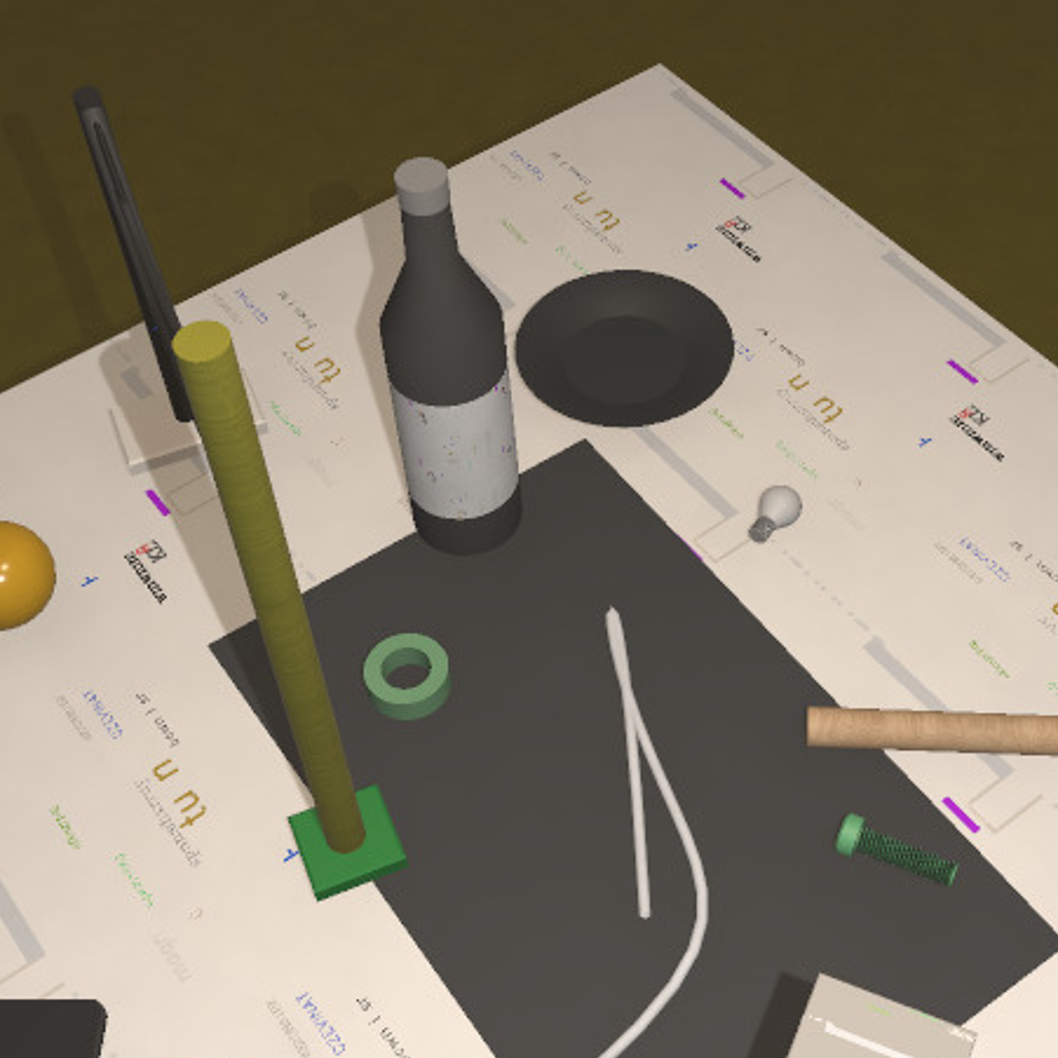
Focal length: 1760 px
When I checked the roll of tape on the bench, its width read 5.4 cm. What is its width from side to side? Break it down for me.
Physical size = 5.4 cm (from the question)
There's nothing to calculate: the width is 5.4 cm.
